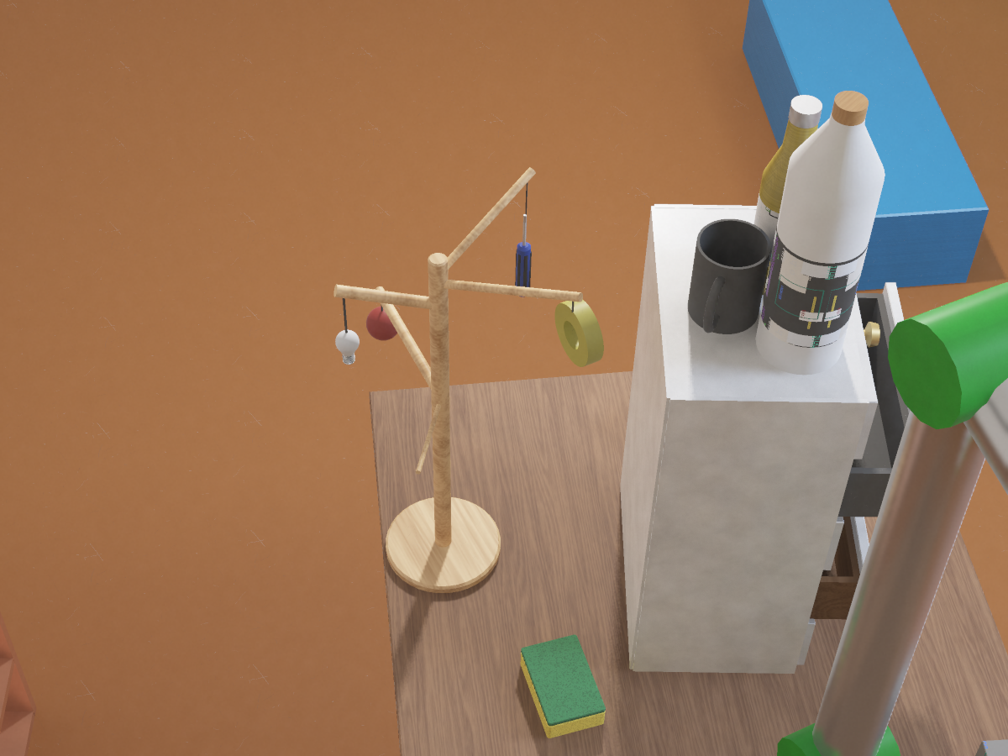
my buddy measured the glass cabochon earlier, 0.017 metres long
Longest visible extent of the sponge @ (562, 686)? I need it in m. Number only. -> 0.11
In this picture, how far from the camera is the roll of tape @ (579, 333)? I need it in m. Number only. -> 1.67
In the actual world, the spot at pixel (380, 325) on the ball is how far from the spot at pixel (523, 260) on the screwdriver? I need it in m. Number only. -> 0.24
